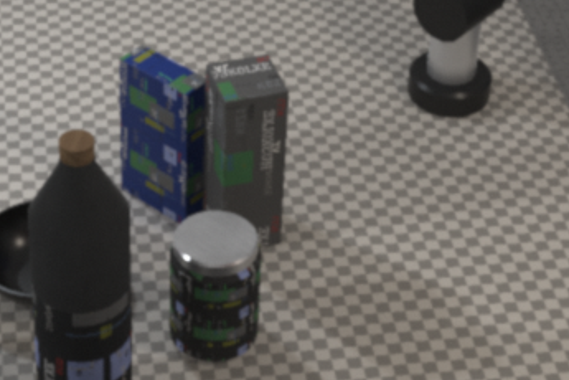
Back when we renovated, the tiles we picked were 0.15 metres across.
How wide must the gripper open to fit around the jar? 0.08 metres.
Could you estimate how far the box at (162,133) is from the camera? 1.77 metres.
